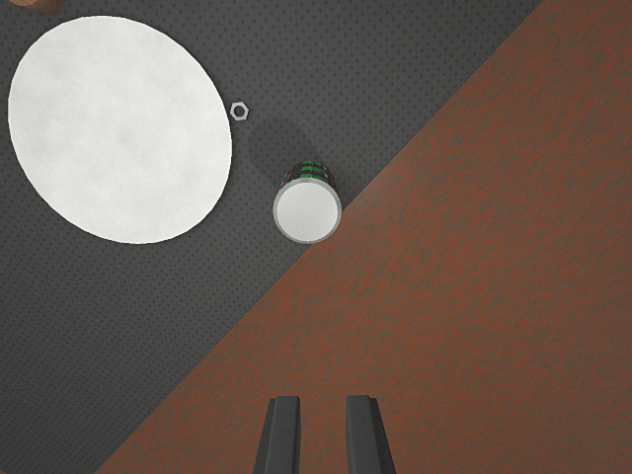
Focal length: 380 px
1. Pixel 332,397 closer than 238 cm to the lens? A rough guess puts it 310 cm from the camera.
Yes.
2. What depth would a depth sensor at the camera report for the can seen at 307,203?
35.7 cm.
